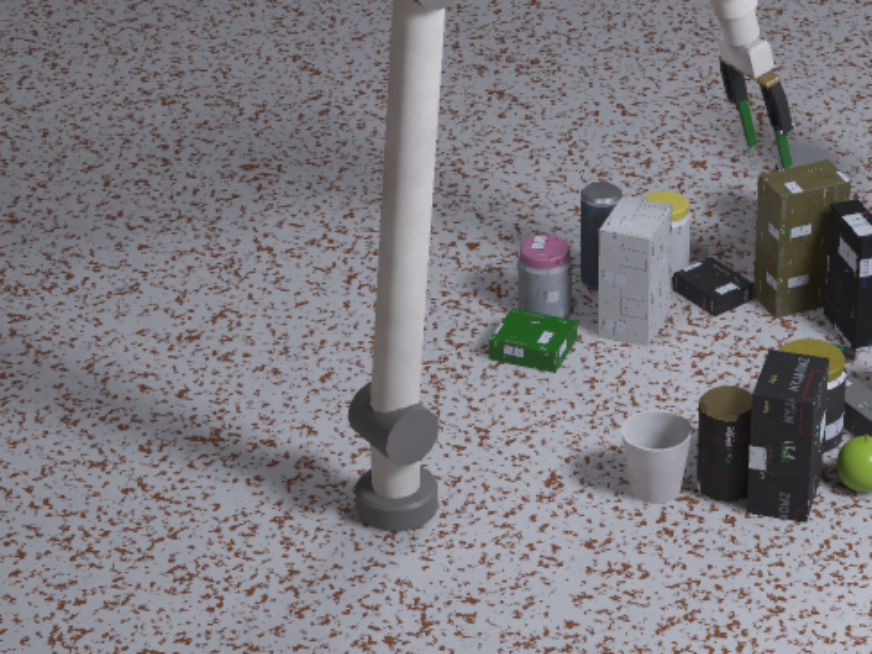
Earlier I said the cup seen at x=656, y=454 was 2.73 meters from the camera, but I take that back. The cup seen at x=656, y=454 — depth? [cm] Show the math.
Real size ≈ 10.7 cm
Endpoints: (656, 410), (656, 503)
Size in pixels = 503 − 410 = 93 px
Focal length ≈ 2550 px
Distance from the camera = focal length × real size ÷ size in pixels = 2550 × 10.7 ÷ 93 = 293.4 cm
